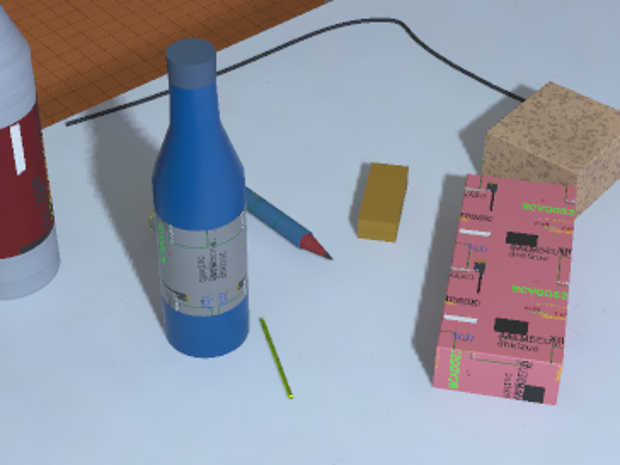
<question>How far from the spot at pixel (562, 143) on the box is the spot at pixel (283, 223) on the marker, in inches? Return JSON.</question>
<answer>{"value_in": 8.7}</answer>
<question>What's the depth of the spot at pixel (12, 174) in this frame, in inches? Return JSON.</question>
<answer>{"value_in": 37.2}</answer>
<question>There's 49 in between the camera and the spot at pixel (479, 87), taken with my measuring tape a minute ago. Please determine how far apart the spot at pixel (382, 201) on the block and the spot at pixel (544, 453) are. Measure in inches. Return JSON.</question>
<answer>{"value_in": 10.1}</answer>
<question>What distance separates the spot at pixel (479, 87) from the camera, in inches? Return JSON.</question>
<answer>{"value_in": 49}</answer>
